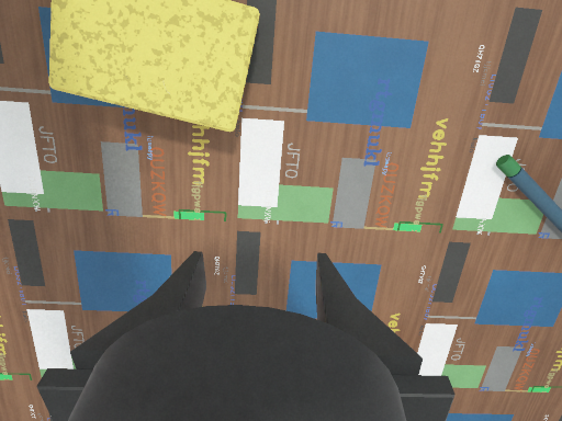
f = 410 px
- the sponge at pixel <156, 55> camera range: 19.5 cm.
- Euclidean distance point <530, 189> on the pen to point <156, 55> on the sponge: 24.1 cm.
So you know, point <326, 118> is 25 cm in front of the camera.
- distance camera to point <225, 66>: 19.8 cm.
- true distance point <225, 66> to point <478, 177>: 18 cm.
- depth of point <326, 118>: 25 cm.
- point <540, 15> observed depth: 23.1 cm.
